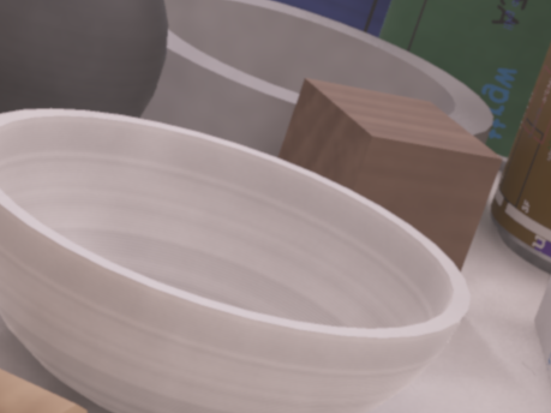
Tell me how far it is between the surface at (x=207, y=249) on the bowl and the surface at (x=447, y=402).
5.4 cm
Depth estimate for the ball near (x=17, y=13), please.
41.7 cm
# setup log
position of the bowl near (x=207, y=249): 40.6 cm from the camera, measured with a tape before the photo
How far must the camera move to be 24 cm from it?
16.6 cm
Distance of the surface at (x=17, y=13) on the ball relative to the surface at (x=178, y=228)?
5.2 cm
